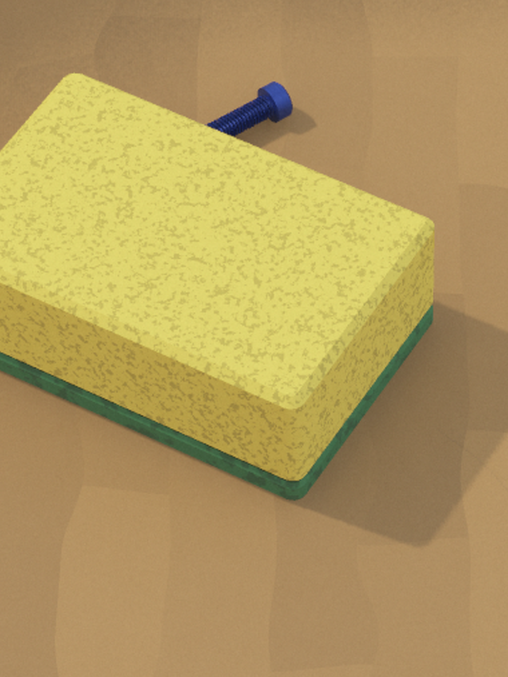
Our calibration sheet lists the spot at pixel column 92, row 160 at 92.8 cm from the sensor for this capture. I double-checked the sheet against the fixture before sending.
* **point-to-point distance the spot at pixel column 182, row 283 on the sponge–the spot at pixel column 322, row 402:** 4.2 cm
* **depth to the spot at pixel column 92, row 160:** 92.8 cm
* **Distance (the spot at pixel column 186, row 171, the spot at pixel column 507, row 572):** 11.9 cm
